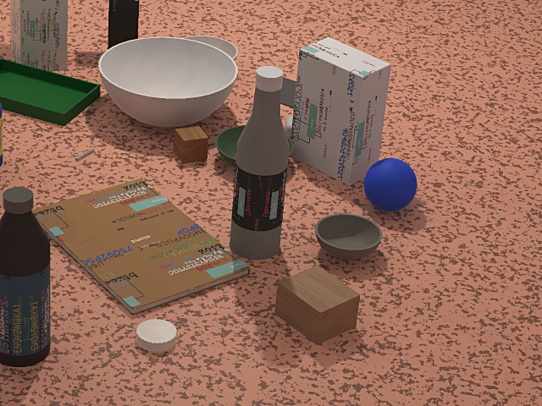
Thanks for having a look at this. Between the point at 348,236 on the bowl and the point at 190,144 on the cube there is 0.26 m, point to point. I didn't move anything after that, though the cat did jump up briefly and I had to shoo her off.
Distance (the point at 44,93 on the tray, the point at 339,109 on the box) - 0.44 m
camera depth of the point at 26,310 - 1.49 m
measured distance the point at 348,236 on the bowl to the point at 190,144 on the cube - 0.26 m
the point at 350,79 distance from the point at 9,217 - 0.55 m
